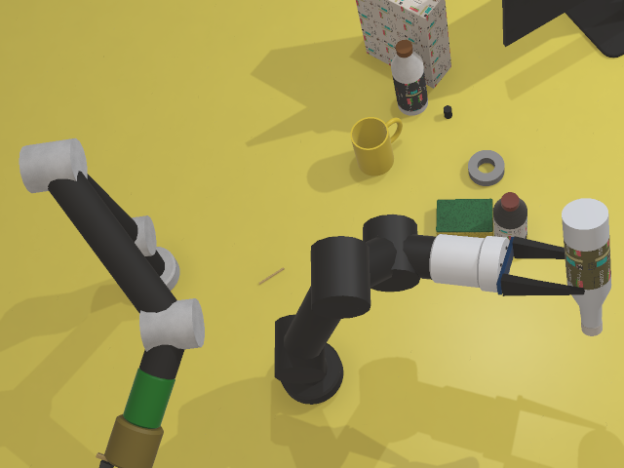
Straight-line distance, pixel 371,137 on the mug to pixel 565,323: 0.5 m.
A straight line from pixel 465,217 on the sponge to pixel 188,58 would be 0.69 m long.
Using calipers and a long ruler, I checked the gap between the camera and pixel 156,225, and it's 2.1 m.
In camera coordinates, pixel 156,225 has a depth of 2.1 m.
